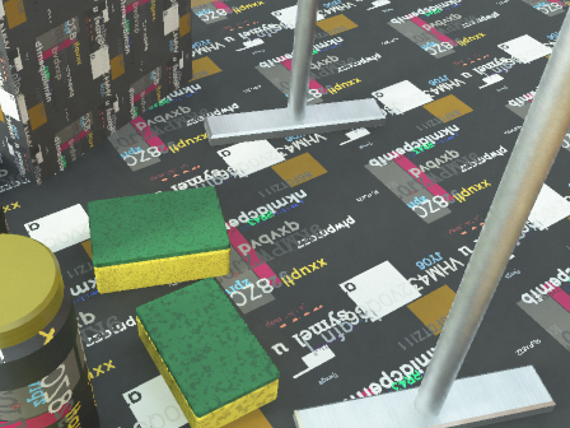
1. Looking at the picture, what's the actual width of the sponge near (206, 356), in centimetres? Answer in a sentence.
My estimate is 6.1 centimeters.
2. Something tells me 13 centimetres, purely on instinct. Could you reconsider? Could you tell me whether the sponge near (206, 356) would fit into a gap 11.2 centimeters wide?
yes
